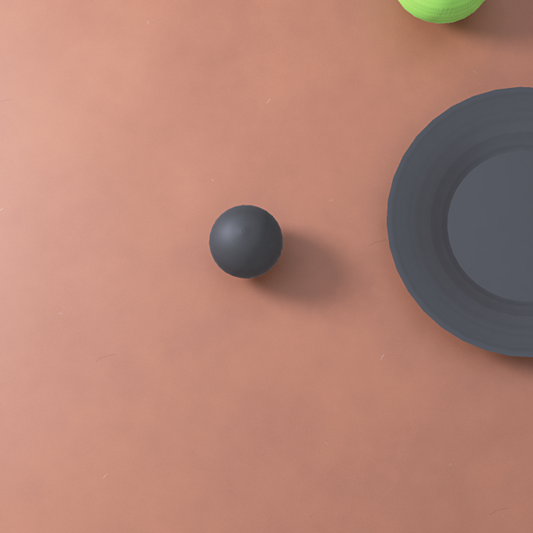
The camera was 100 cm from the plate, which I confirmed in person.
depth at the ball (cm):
95.8
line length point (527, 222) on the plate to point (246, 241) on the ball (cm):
16.4
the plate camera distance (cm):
100
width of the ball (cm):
4.1
